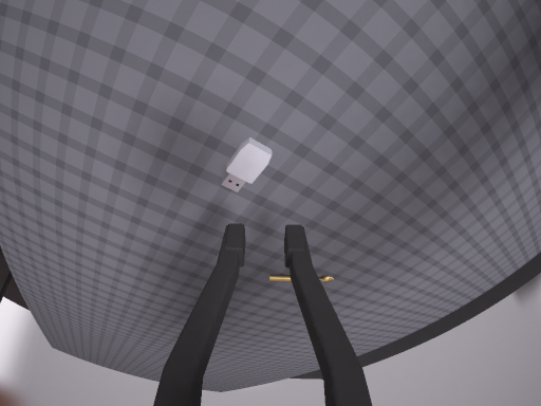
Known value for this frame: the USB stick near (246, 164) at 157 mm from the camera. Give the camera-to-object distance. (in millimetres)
157
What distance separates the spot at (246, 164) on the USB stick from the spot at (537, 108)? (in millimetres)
227
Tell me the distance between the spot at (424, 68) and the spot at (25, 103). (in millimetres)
249
